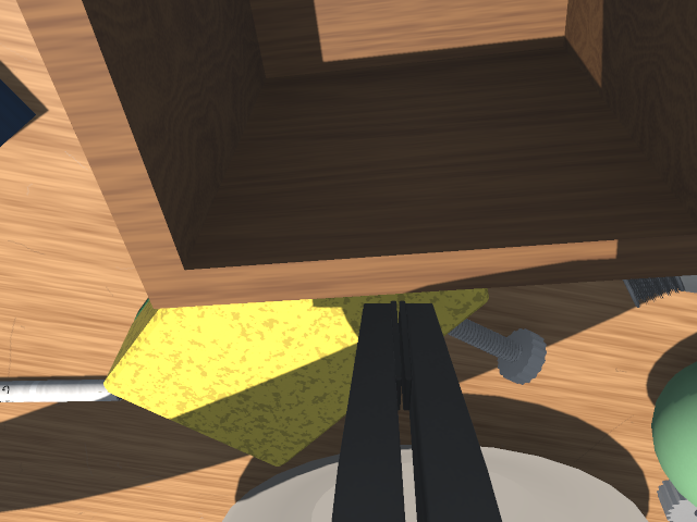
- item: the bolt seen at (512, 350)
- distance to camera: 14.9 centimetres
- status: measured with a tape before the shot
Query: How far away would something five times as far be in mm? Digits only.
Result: 745
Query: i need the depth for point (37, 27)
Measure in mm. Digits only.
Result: 51
